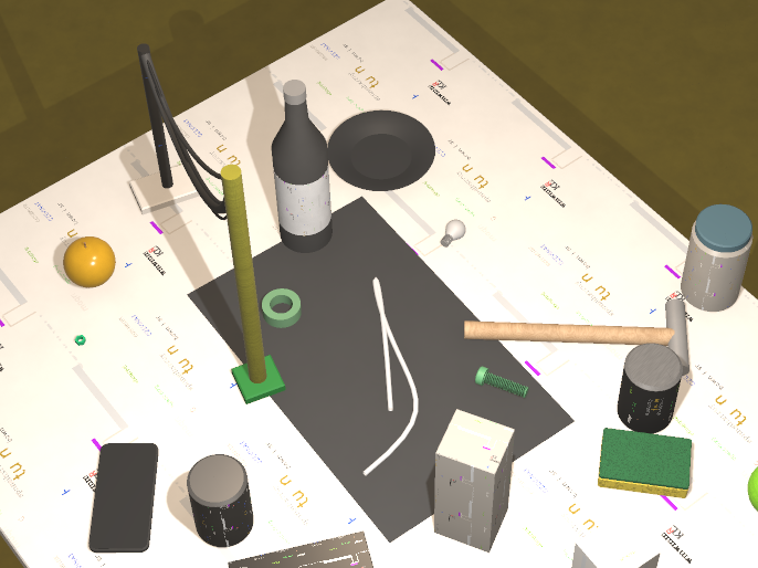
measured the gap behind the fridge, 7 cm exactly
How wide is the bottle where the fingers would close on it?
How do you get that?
Depth ≈ 225.6 cm
Edge pixels: (273, 168), (327, 163)
Span in pixels = √((327 − 273)² + (168 − 163)²) = 54 px
Focal length ≈ 1660 px
Actual span = depth × span in pixels / focal length = 225.6 × 54 / 1660 = 7.3 cm
